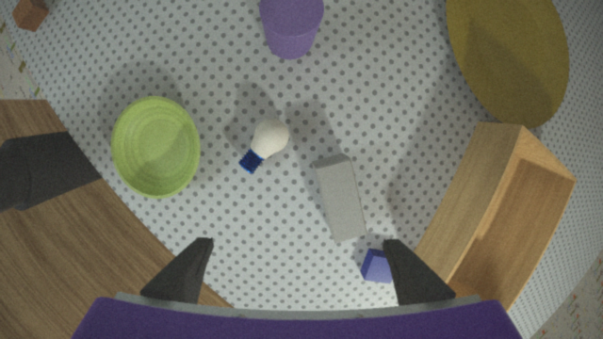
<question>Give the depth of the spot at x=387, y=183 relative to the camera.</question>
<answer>About 269 mm.</answer>
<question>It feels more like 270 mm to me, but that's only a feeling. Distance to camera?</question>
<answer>About 269 mm.</answer>
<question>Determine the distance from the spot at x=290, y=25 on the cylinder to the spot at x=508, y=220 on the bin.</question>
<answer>About 321 mm.</answer>
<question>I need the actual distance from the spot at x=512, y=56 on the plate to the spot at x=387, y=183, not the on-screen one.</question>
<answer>About 209 mm.</answer>
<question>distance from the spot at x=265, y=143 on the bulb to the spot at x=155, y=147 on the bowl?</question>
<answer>About 109 mm.</answer>
